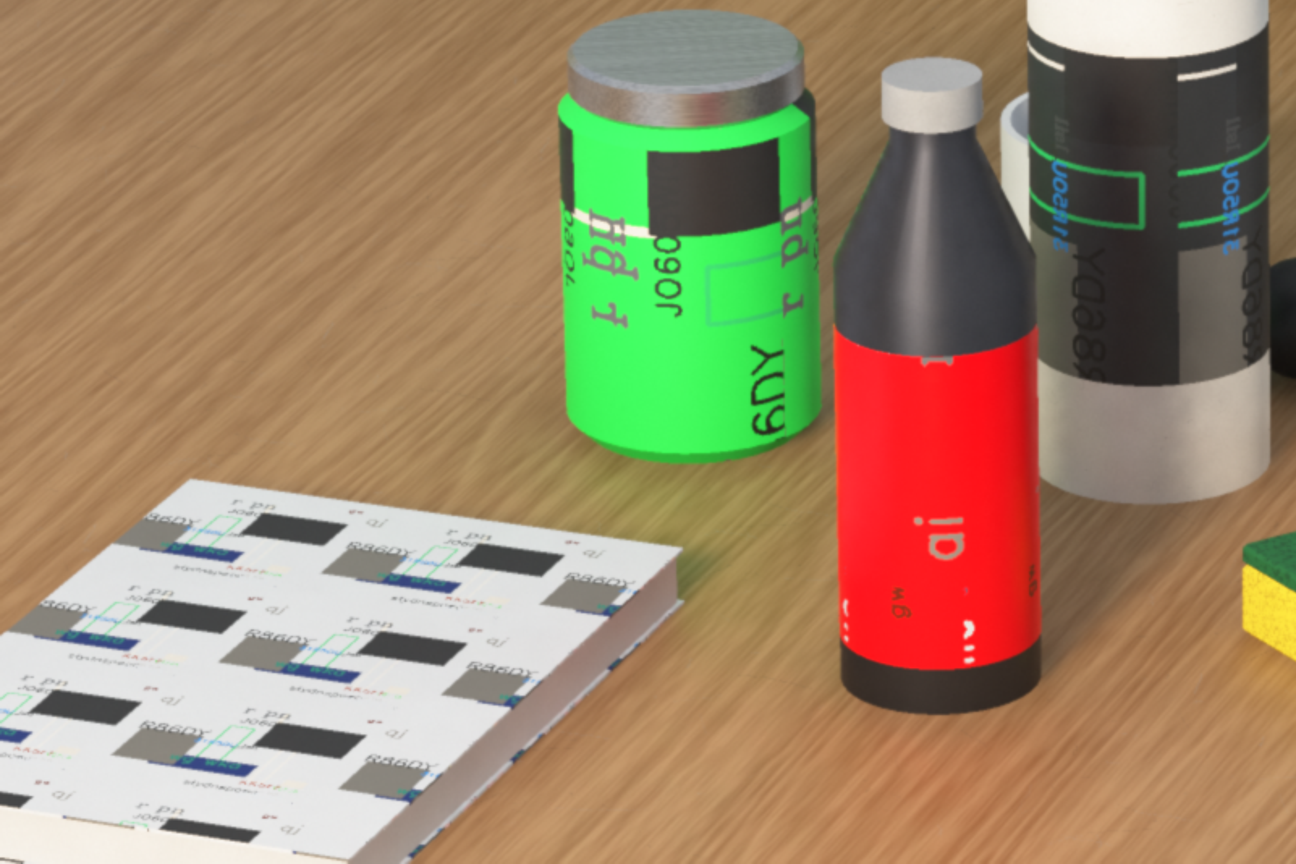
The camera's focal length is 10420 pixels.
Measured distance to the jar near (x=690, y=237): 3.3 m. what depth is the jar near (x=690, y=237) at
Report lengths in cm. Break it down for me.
Distance from the camera ~ 330.0 cm (from the question)
There's nothing to calculate: the depth is 330.0 cm.
